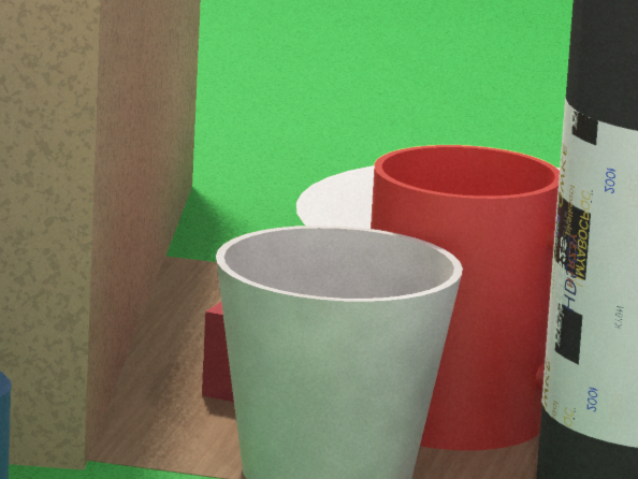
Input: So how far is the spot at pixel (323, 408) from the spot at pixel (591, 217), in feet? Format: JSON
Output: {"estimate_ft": 0.4}
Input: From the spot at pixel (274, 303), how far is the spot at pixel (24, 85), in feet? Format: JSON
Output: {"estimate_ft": 0.4}
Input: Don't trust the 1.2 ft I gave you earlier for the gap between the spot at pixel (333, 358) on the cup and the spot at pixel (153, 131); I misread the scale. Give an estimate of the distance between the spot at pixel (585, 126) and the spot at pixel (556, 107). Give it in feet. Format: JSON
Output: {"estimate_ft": 2}
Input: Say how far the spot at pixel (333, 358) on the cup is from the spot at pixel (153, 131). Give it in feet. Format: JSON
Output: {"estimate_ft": 0.8}
